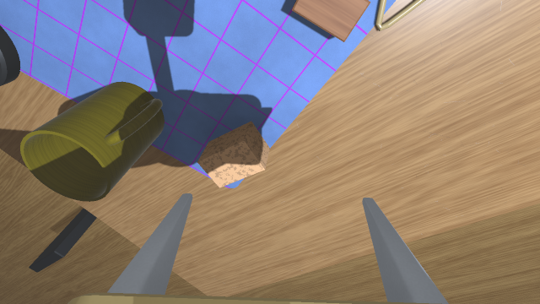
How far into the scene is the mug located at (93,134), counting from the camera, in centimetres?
23.5 centimeters
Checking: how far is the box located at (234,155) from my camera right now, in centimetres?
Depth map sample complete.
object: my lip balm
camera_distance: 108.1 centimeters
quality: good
29.3 centimeters
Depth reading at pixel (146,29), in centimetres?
27.3 centimeters
